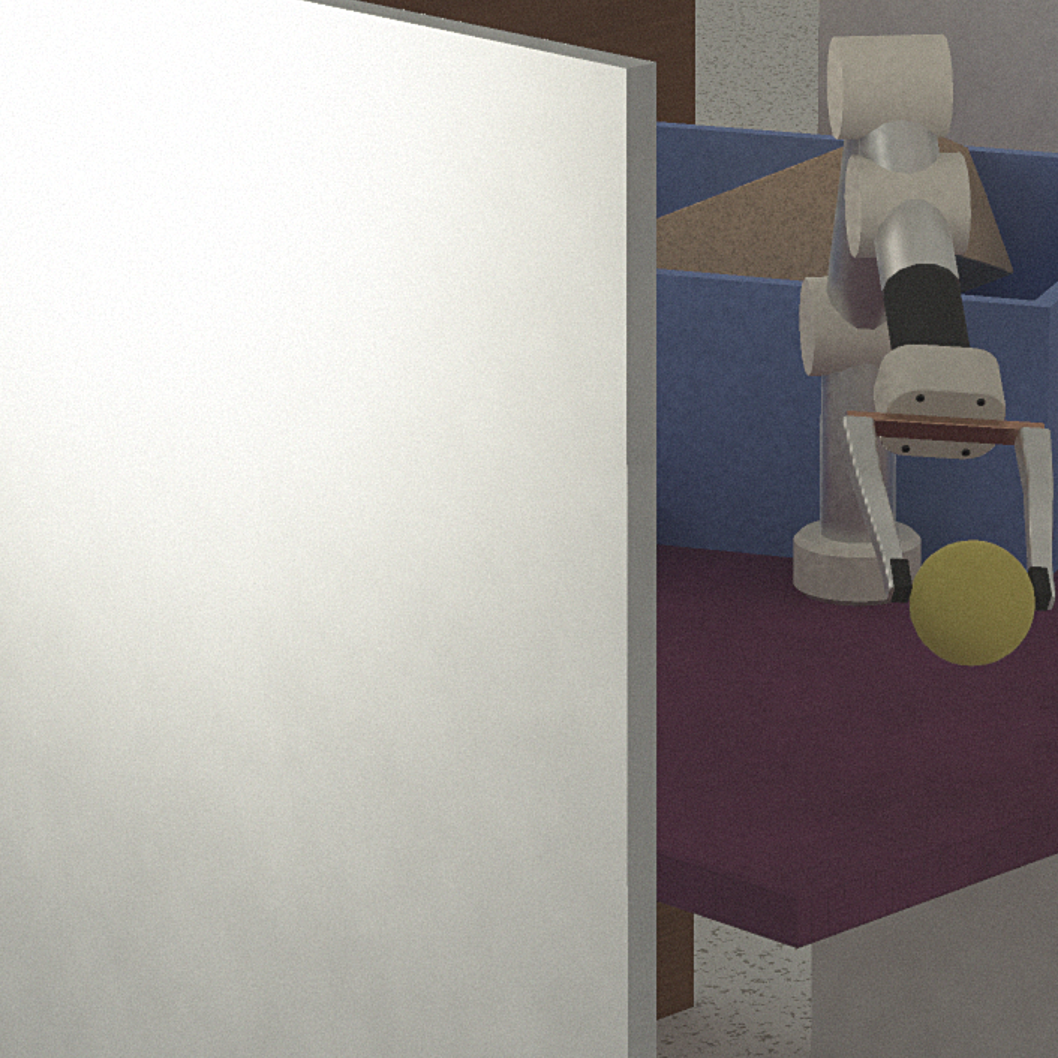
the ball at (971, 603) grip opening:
0.2 feet
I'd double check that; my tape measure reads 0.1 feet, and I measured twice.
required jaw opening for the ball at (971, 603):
0.1 feet
